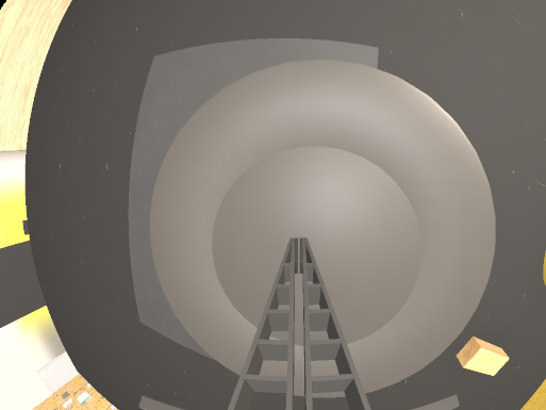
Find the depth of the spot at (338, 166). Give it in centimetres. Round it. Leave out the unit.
14
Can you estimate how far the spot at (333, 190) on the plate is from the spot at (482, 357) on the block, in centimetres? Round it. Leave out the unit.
20
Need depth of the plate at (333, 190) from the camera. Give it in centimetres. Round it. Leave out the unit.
14
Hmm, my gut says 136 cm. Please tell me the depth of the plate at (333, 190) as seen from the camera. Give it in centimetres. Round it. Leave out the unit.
14
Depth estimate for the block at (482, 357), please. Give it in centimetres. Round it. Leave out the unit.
10
